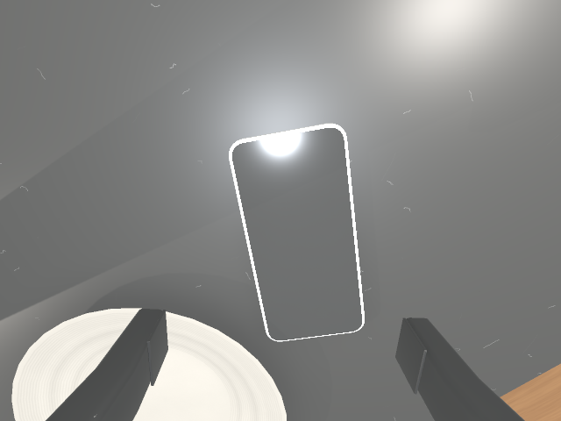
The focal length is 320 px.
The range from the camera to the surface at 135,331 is 4.2 inches.
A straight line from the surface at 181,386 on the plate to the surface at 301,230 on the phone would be 6.2 inches long.
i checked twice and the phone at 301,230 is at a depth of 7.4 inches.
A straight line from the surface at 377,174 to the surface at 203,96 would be 4.2 inches long.
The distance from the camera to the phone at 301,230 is 7.4 inches.
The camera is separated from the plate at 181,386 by 9 inches.
